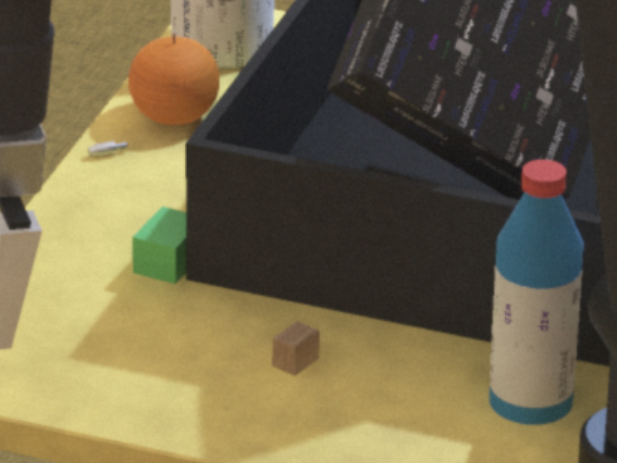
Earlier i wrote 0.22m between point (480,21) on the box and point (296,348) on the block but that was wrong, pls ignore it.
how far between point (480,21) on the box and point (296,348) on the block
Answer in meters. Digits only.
0.28
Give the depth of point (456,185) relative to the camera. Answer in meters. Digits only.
2.83
